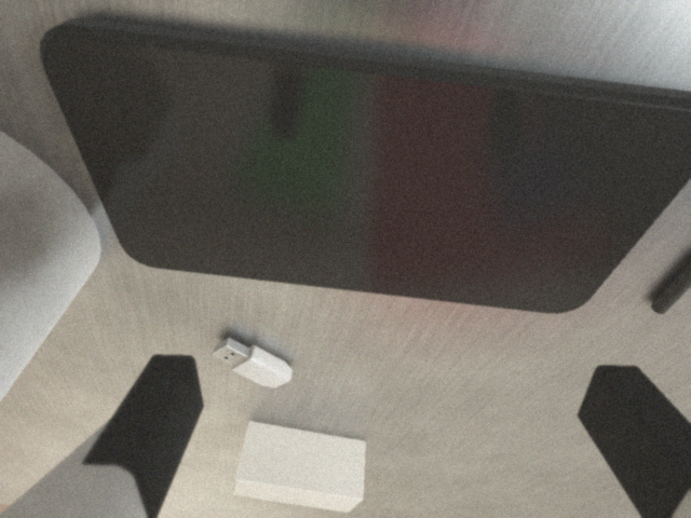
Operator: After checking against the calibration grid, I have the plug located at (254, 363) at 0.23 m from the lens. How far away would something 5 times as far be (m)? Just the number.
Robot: 1.15
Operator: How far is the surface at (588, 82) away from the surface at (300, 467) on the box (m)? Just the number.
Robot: 0.298
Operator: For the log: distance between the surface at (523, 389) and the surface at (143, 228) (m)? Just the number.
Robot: 0.231
